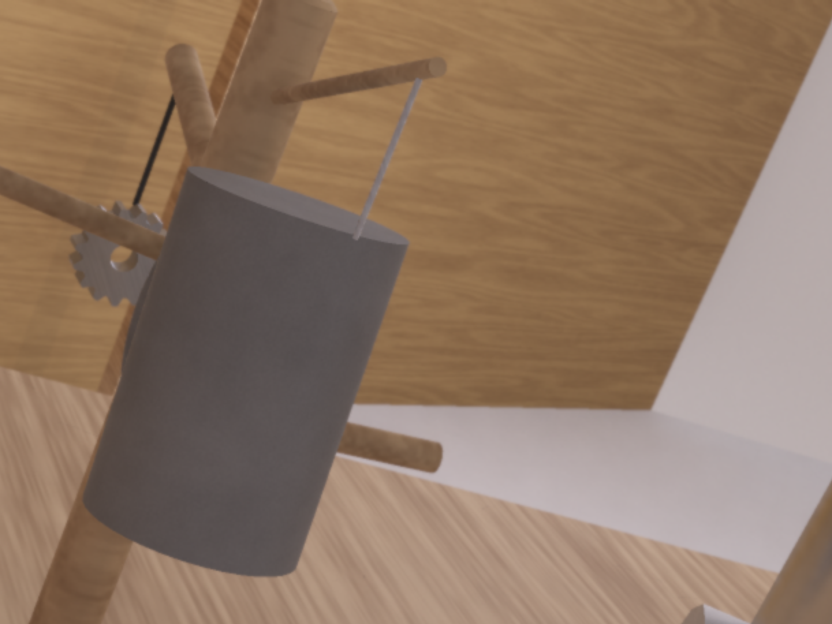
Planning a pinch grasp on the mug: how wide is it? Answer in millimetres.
66
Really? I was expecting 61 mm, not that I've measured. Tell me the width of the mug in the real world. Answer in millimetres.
66
